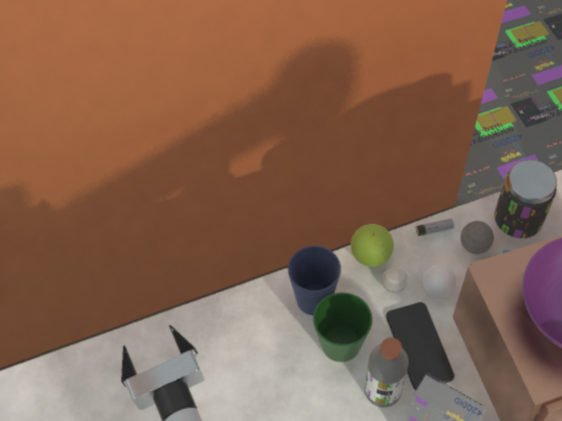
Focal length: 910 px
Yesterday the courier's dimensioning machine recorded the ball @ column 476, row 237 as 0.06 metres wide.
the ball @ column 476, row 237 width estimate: 0.06 metres
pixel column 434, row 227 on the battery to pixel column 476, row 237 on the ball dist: 0.09 metres
